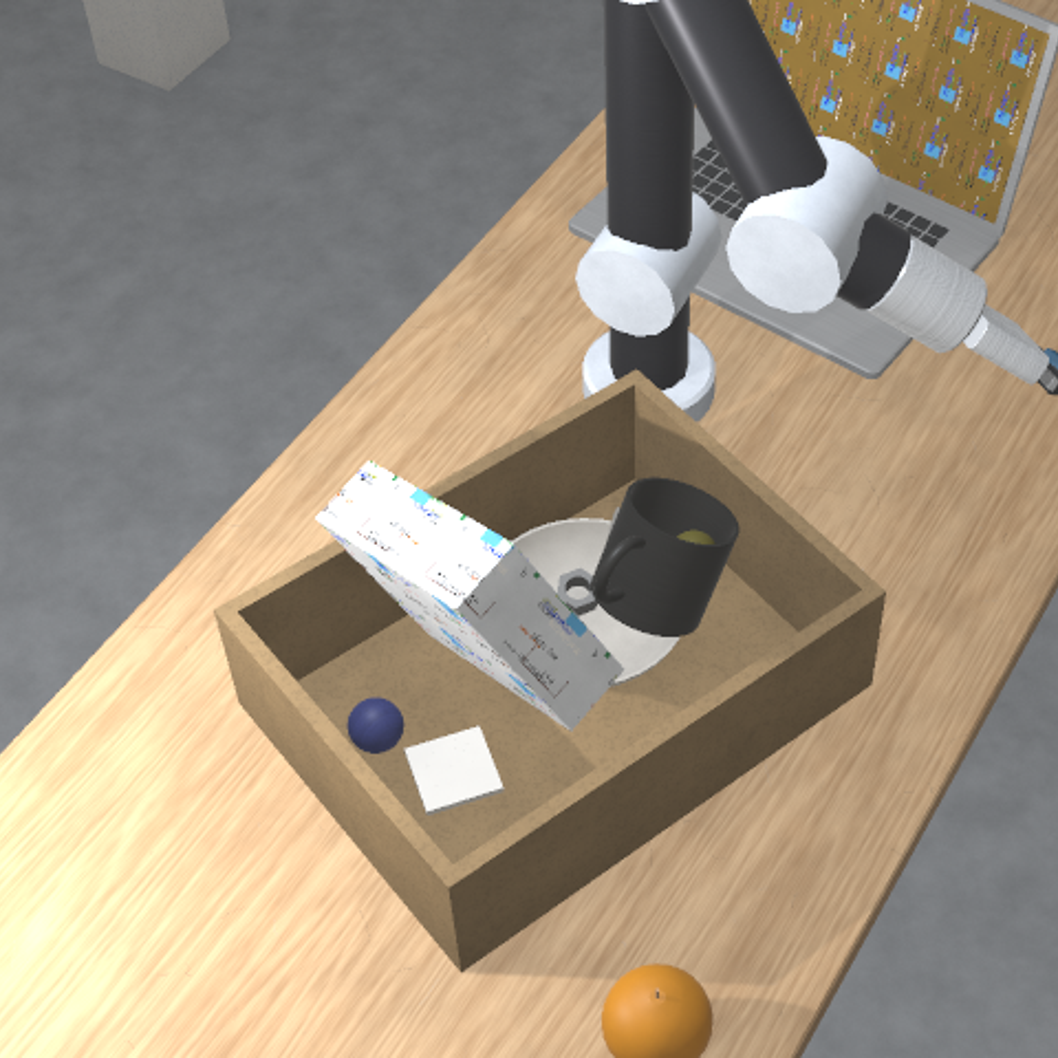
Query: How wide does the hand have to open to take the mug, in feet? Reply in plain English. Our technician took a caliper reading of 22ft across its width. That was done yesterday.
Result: I think there's been a mix-up: it looks like 0.3ft, not 22ft.
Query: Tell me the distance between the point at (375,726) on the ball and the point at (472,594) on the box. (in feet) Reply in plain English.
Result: About 0.7ft, straight-line.
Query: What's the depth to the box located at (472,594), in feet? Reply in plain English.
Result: I'd estimate 4.3ft.
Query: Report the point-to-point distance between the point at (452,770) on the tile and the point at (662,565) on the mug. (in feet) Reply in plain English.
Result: ~0.7ft
